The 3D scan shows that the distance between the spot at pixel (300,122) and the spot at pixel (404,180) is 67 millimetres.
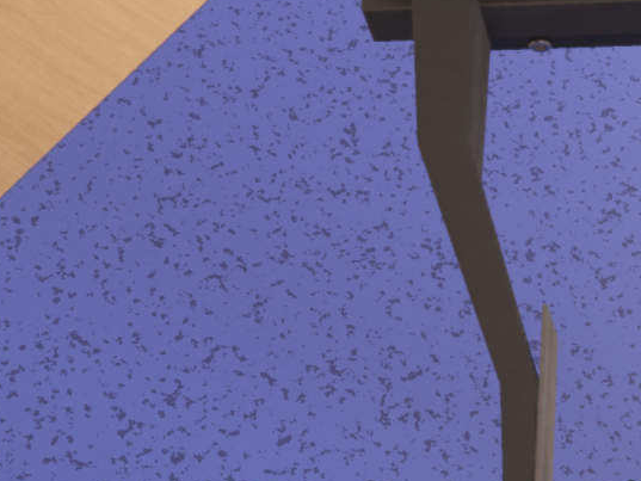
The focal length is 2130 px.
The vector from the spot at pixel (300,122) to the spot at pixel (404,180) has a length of 67 millimetres.
